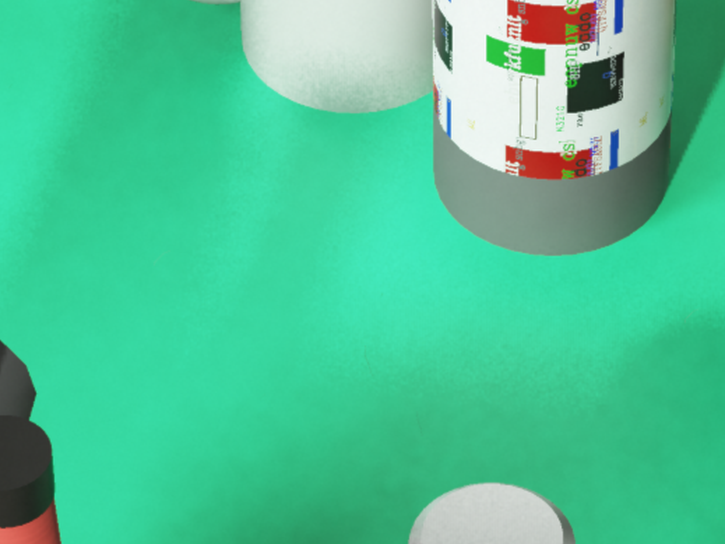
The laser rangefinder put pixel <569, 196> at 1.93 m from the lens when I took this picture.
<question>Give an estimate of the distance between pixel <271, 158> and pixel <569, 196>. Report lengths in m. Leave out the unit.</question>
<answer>0.12</answer>
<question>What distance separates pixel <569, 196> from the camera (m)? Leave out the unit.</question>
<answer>1.93</answer>
